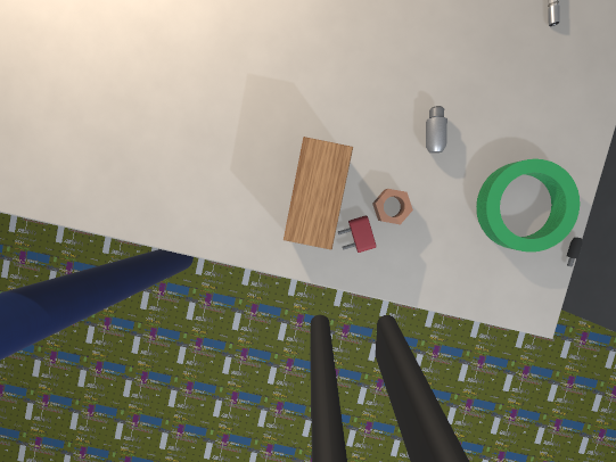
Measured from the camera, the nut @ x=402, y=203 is 388 millimetres away.
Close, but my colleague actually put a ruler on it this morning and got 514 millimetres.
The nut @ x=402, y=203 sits 514 millimetres from the camera.
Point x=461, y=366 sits 1508 millimetres from the camera.
